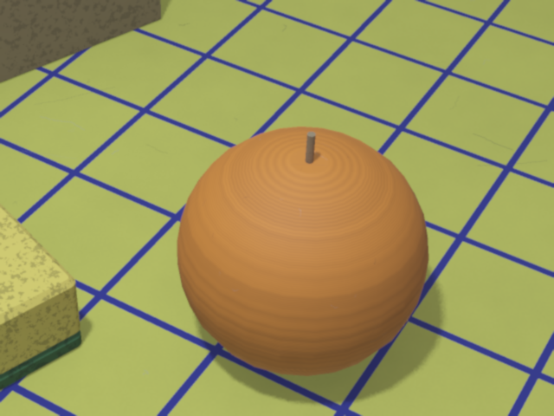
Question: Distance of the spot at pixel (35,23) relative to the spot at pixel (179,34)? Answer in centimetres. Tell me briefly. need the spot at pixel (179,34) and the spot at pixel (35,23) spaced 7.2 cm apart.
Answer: Estimated: 6.9 cm.

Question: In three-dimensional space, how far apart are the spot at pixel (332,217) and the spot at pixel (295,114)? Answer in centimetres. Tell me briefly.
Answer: Around 15.5 cm.

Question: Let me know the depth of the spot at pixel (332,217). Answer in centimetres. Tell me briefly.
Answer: Looks like 33.8 cm.

